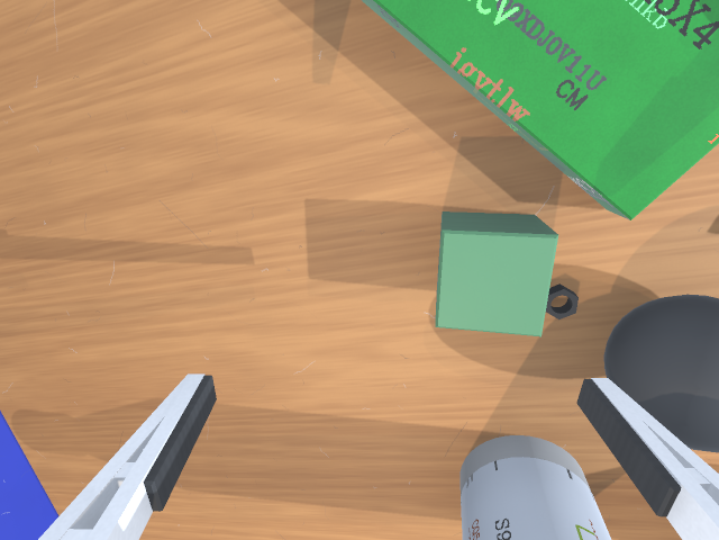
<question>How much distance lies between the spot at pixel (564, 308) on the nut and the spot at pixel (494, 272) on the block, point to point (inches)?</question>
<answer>2.3 in.</answer>
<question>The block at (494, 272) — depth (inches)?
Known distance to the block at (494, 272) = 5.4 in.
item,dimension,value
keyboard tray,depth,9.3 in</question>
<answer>5.4 in.</answer>
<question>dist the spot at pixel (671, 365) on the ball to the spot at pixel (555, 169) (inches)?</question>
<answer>3.2 in.</answer>
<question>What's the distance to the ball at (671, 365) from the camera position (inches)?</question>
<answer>5 in.</answer>
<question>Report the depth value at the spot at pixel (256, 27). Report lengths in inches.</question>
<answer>6.4 in.</answer>
